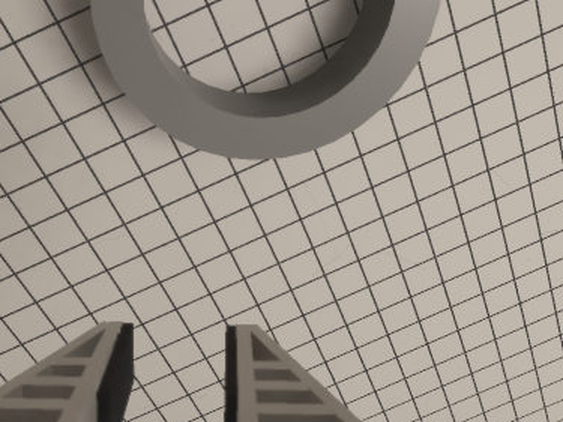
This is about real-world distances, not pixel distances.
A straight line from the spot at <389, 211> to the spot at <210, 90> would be 93 mm long.
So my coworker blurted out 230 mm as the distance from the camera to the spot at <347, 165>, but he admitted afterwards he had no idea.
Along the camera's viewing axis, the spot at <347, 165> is 245 mm out.
